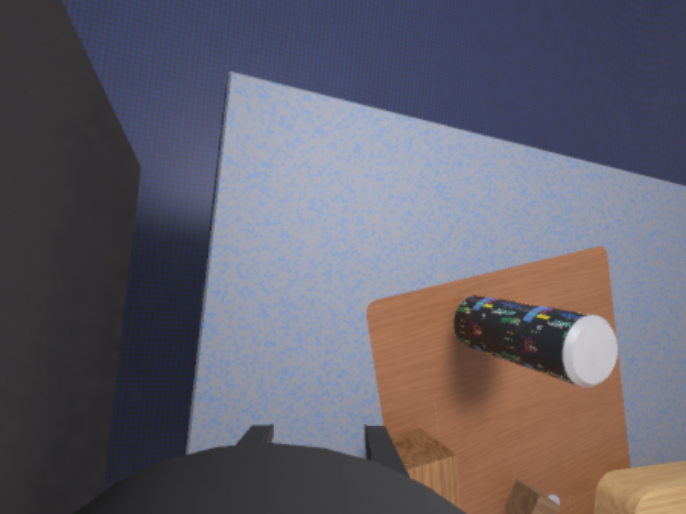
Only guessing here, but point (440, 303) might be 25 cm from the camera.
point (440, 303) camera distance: 41.7 cm
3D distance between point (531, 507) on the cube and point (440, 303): 22.7 cm
